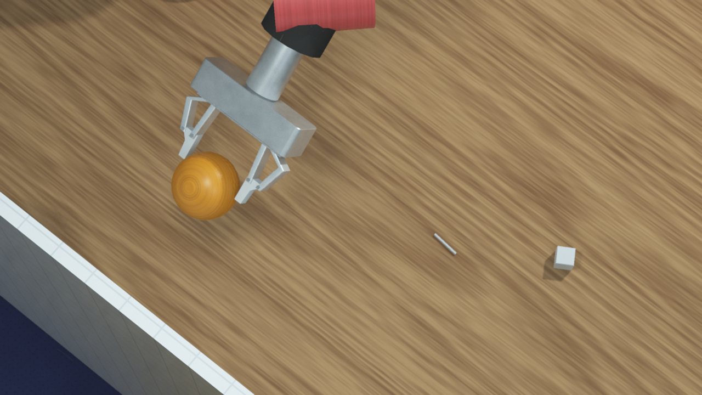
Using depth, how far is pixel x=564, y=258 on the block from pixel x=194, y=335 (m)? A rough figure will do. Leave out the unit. 0.5
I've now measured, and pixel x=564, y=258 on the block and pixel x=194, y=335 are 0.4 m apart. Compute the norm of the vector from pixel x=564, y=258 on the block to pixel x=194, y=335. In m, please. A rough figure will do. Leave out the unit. 0.4
